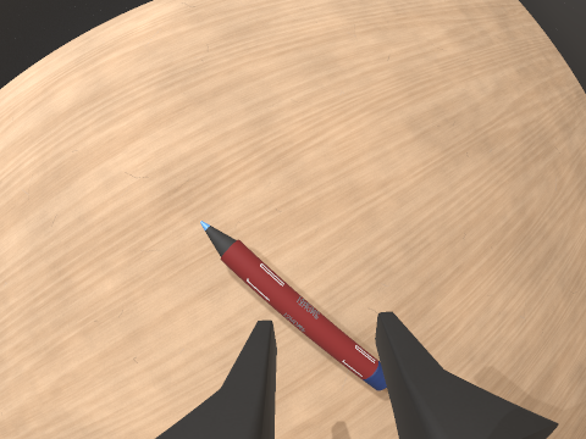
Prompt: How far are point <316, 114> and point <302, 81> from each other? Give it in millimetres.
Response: ~29 mm

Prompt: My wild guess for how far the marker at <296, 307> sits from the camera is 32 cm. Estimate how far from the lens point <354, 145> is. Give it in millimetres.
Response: ~203 mm

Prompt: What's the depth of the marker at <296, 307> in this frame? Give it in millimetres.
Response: ~163 mm

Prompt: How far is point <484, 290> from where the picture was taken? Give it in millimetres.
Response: ~199 mm

